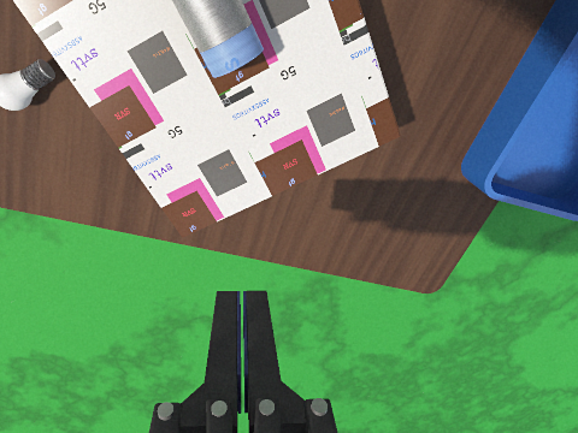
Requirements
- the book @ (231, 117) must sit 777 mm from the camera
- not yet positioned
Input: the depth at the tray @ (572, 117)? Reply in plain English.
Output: About 263 mm from the camera.
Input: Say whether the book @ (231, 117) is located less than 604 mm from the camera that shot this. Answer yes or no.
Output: yes
